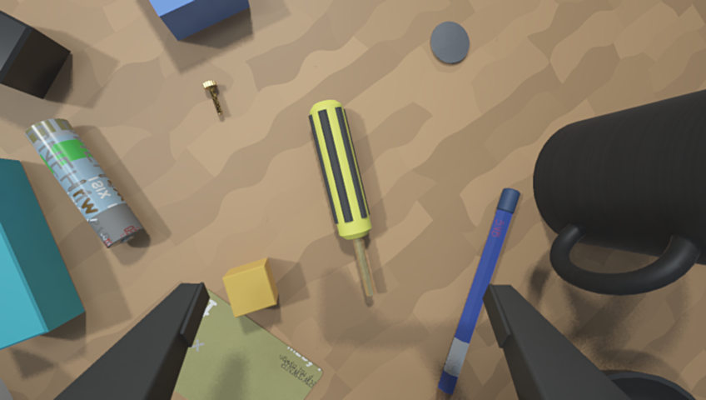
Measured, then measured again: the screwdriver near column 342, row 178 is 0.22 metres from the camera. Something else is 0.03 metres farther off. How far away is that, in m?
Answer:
Going by the figure you gave, it's 0.25 metres.
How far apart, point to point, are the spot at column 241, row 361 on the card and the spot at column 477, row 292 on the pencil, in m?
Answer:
It comes to 0.174 metres.
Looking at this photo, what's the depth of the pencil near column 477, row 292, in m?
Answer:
The camera is 0.251 metres from the pencil near column 477, row 292.
